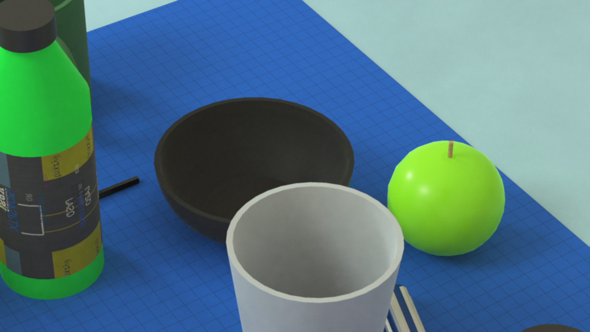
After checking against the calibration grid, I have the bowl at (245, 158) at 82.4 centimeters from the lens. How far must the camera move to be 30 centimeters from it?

52.4 centimeters.

